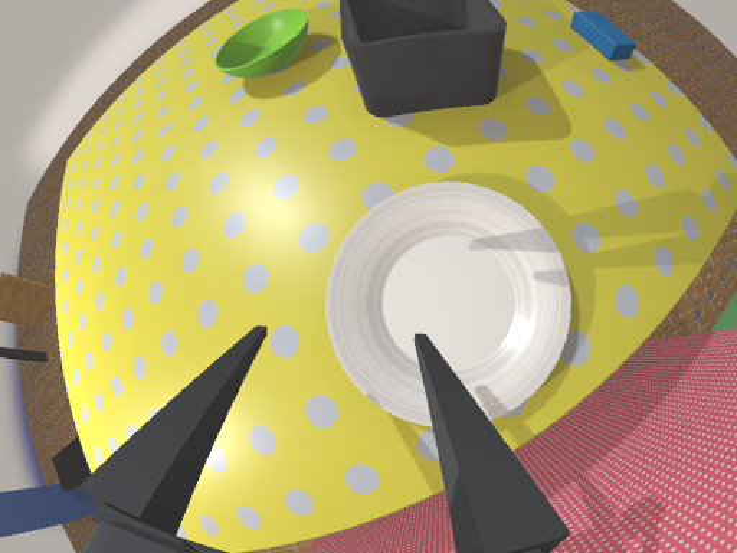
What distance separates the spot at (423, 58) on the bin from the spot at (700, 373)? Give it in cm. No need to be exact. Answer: Around 56cm.
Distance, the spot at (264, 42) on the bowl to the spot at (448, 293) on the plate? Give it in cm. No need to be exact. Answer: Just about 38cm.
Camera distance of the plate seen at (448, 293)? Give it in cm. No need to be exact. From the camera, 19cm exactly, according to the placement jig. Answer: No need to estimate: it's 19cm.
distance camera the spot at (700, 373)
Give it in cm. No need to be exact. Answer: 25cm from the camera.
